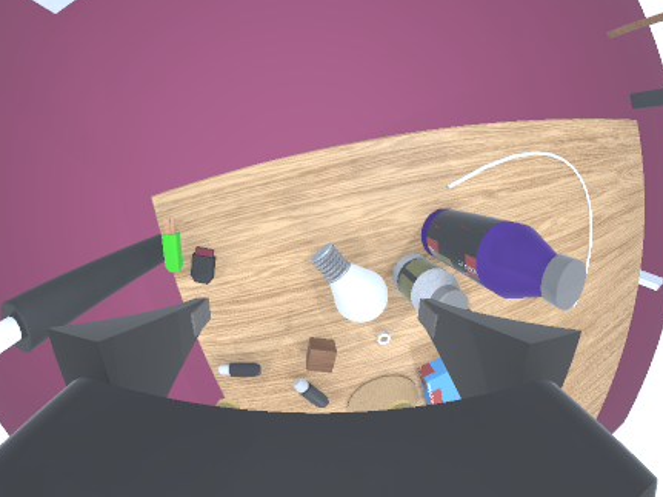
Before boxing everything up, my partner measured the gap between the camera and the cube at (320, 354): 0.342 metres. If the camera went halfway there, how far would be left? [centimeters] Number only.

17.1

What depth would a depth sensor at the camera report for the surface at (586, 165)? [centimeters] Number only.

36.7

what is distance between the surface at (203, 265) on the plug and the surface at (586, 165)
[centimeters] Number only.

64.8

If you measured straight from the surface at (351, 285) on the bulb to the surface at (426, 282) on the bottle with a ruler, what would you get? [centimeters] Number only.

7.9

